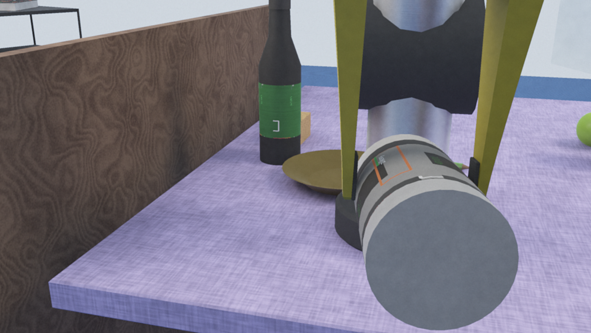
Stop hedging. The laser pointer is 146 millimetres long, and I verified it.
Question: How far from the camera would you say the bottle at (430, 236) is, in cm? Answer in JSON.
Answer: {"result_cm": 20.7}

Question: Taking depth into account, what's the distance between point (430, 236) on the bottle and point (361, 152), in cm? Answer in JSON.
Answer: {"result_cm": 59.9}

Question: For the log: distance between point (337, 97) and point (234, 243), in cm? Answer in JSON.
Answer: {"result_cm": 71.8}

